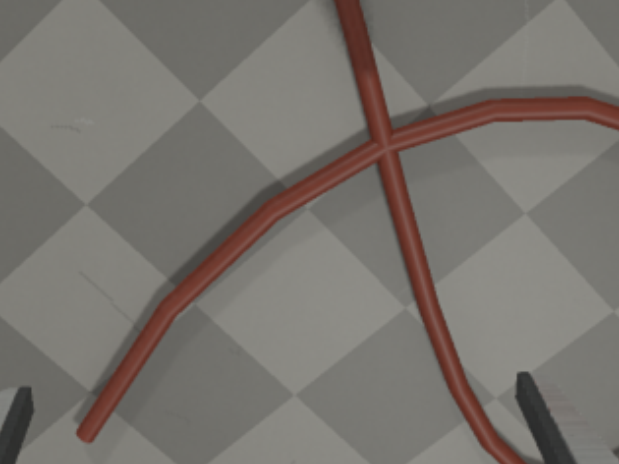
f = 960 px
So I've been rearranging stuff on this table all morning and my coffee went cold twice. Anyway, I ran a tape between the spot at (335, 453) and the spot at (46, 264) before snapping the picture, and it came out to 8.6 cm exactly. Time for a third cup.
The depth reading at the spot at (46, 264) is 21.3 cm.
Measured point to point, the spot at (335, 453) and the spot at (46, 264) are 8.6 cm apart.
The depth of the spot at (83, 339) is 22.2 cm.
